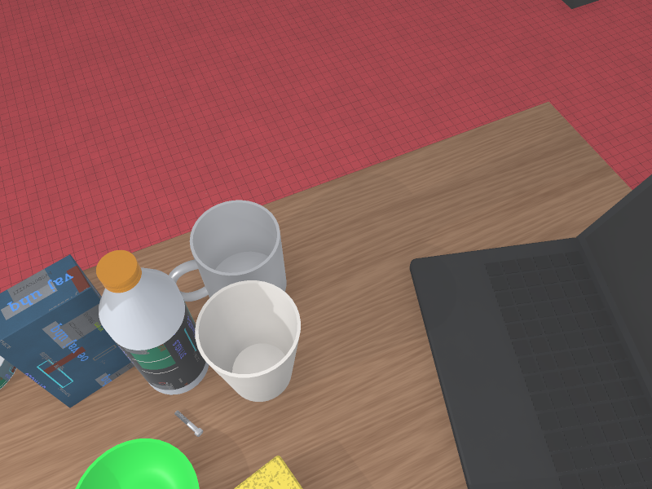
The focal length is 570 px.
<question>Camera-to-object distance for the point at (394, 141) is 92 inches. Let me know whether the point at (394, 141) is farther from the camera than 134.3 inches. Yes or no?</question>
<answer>No</answer>
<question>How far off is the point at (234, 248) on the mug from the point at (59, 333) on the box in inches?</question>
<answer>Roughly 11.4 inches</answer>
